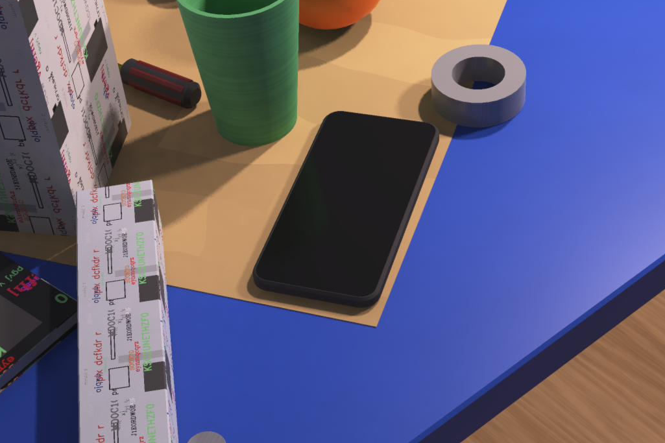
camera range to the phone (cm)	77.2
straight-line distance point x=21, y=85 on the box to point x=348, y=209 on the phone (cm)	19.4
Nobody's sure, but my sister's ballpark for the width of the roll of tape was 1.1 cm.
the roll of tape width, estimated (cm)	5.5
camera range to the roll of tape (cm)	80.9
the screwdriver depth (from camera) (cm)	86.1
